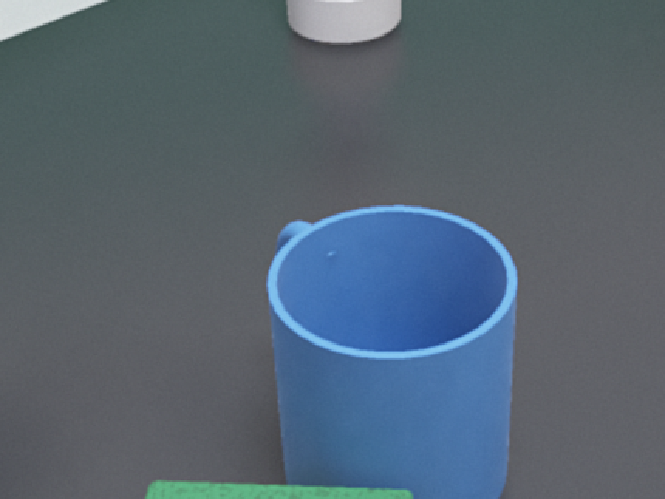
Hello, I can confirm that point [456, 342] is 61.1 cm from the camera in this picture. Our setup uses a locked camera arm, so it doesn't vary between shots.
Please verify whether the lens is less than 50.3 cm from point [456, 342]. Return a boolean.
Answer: False
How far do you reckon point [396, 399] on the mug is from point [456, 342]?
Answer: Roughly 3.9 cm.
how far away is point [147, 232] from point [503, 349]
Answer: Roughly 34.5 cm.
